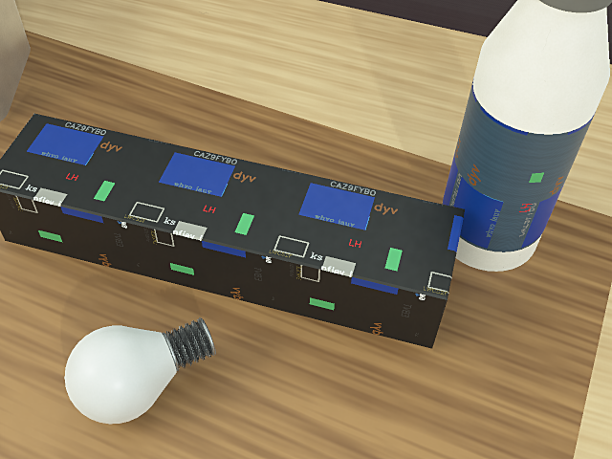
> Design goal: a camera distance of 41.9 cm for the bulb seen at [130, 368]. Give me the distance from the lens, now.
27.7 cm or so.
